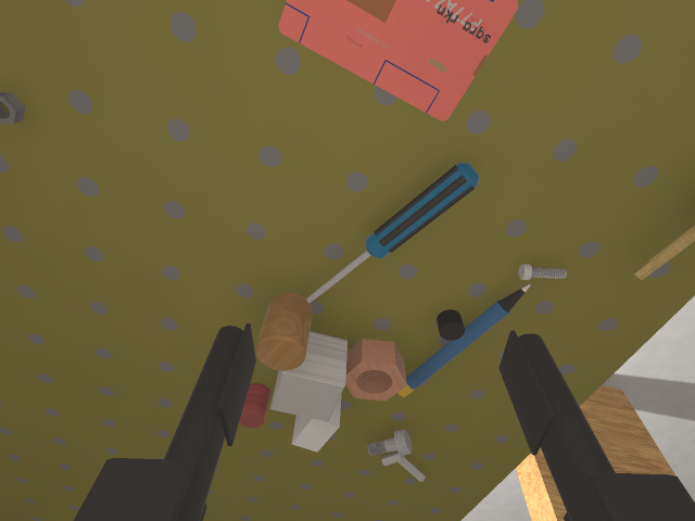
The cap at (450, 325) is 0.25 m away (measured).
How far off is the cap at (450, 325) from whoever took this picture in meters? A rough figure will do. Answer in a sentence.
The distance from the camera to the cap at (450, 325) is 0.25 m.
